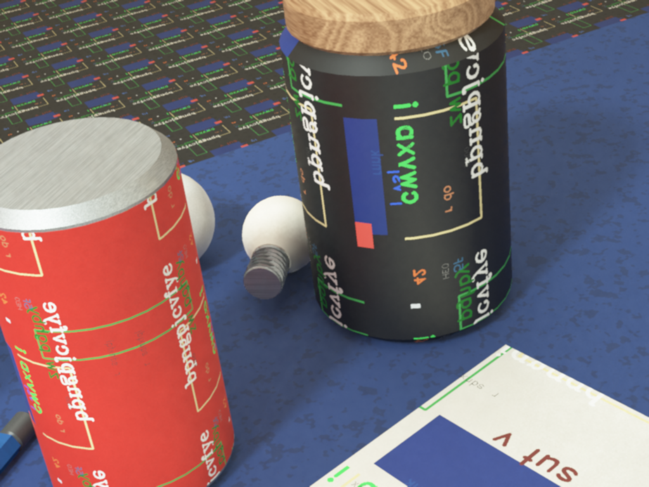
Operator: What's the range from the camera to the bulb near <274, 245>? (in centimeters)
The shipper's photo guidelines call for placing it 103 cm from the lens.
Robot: 47
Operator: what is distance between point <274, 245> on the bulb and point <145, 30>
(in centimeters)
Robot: 288
